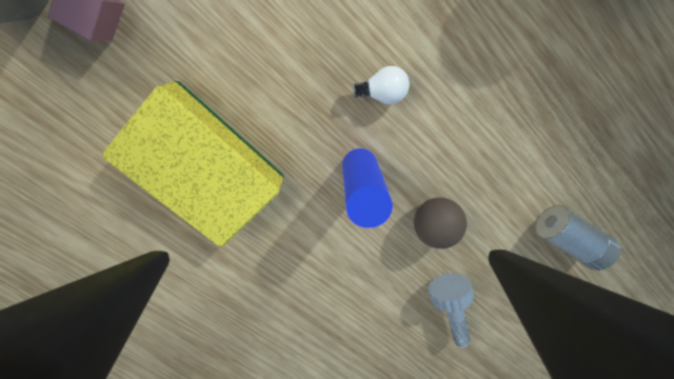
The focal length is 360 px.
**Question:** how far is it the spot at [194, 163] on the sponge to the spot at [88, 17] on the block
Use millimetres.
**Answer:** 112

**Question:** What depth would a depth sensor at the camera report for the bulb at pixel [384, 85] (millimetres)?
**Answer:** 256

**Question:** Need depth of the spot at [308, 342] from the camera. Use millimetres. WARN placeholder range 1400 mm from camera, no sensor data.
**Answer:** 381

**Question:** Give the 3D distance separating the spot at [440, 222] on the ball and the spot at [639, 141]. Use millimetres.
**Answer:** 183

